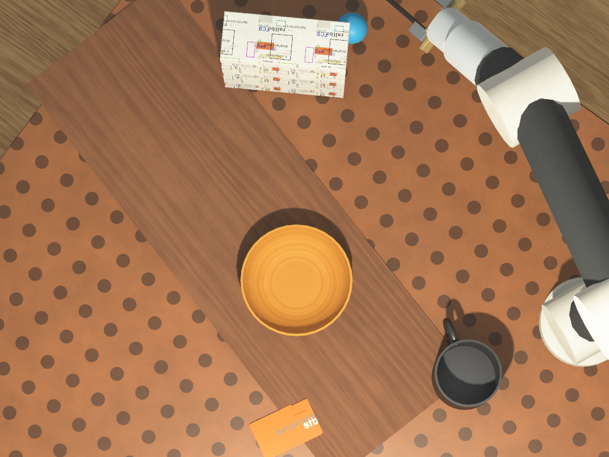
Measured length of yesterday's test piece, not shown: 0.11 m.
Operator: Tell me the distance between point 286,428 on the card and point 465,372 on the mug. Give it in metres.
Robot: Approximately 0.25 m.
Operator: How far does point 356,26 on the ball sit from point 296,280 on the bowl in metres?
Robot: I get 0.35 m.
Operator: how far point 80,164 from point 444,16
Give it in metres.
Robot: I get 0.55 m.
